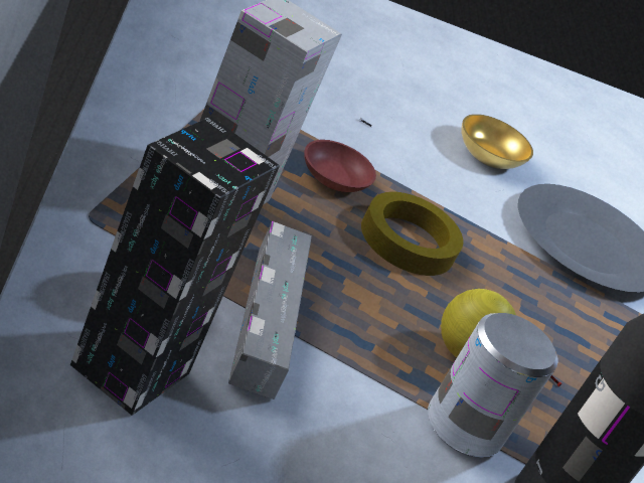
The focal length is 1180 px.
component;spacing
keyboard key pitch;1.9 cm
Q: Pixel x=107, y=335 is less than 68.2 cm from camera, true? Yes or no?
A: No
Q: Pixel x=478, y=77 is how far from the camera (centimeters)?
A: Roughly 163.4 cm
